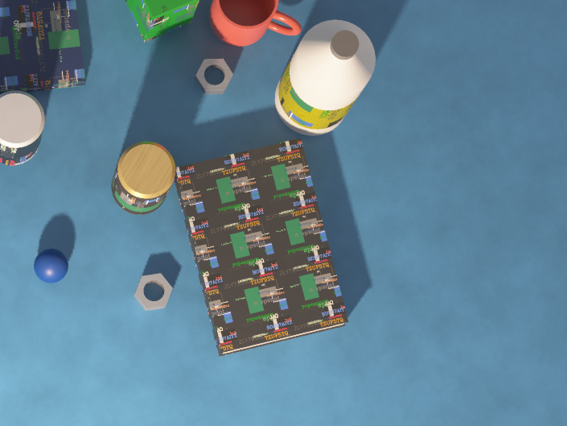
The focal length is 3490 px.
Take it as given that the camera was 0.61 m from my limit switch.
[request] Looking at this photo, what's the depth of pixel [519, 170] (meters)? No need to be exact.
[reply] 4.1 m or so.
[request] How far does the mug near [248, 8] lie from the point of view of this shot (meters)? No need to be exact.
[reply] About 4.1 m.
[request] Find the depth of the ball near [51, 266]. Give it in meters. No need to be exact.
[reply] The depth is 4 m.
